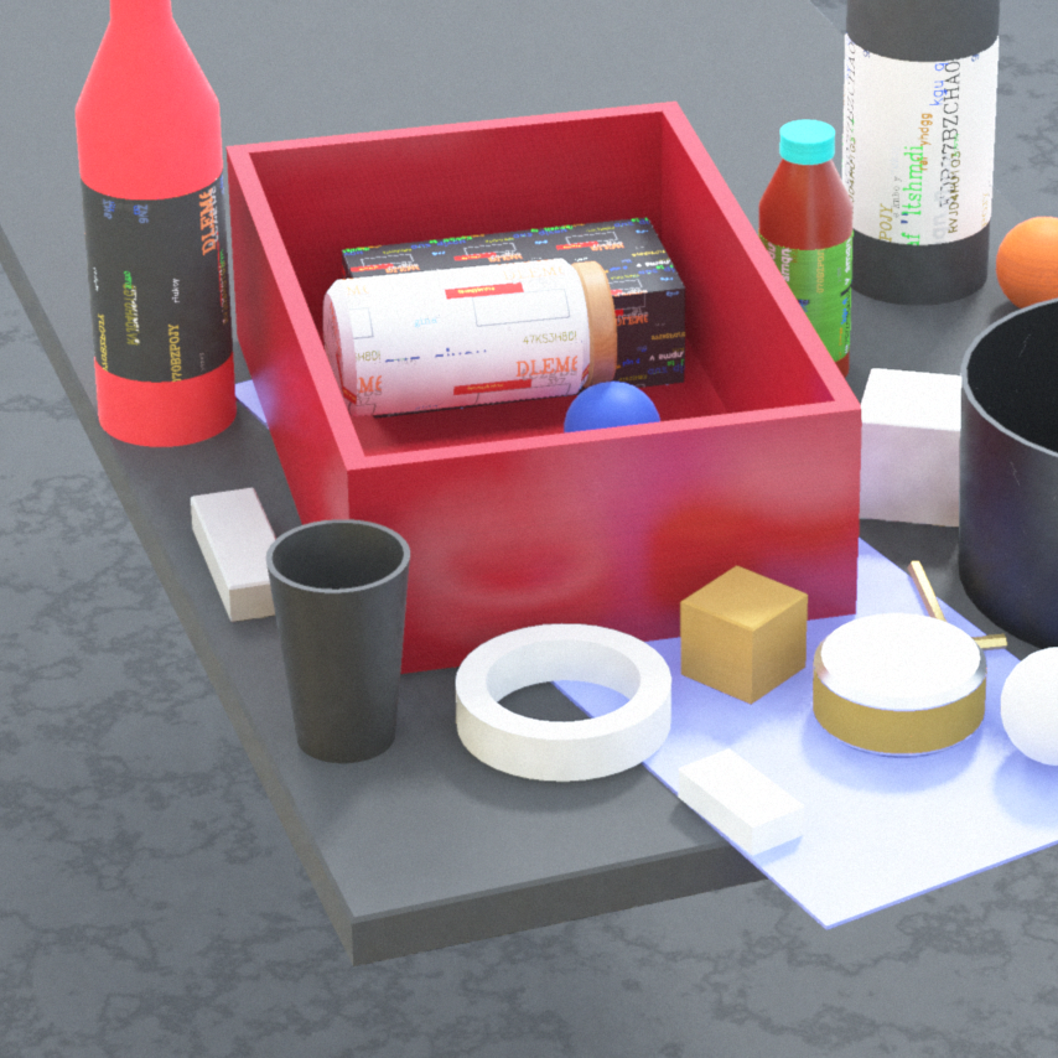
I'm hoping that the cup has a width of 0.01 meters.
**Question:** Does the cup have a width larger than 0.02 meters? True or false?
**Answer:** True.

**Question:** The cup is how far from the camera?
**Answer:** 1.96 meters.

